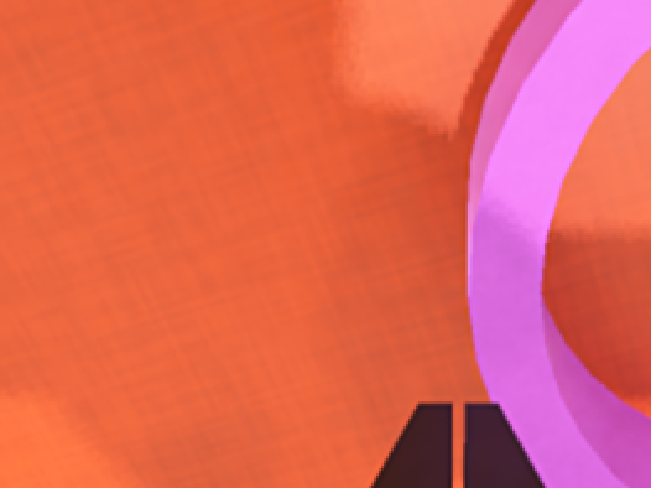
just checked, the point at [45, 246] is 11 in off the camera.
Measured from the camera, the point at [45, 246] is 11 in away.
